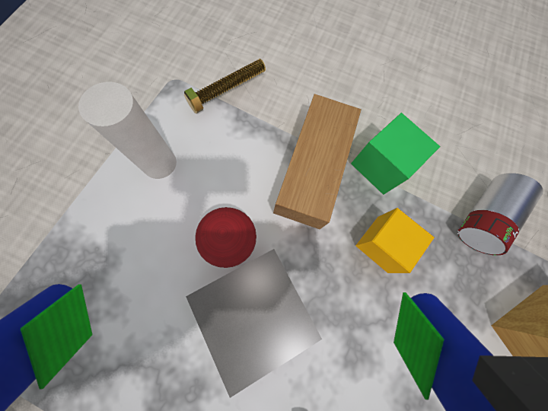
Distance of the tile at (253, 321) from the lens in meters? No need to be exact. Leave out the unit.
0.18
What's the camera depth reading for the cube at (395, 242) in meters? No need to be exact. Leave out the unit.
0.17
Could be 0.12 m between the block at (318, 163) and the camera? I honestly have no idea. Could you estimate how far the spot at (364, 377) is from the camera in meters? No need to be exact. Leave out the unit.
0.18
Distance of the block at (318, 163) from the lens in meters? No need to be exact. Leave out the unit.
0.19
